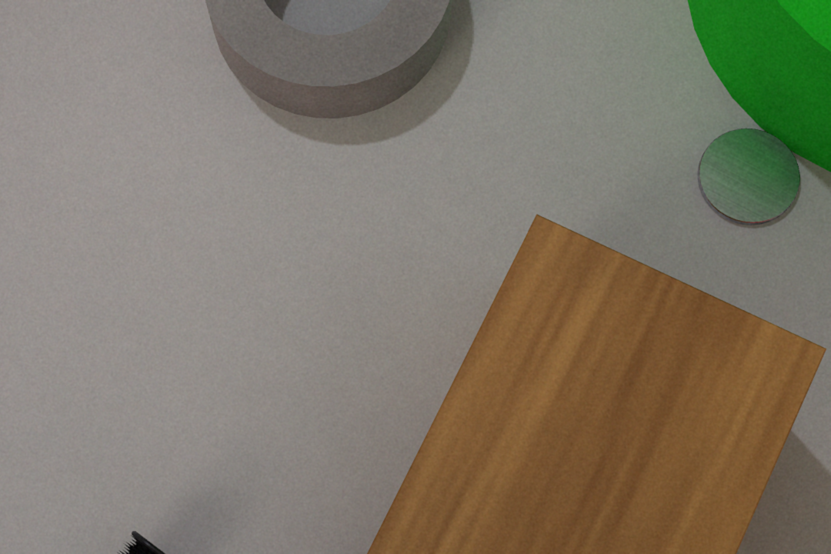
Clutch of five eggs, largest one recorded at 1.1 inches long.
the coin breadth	0.9 inches
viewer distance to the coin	13.8 inches
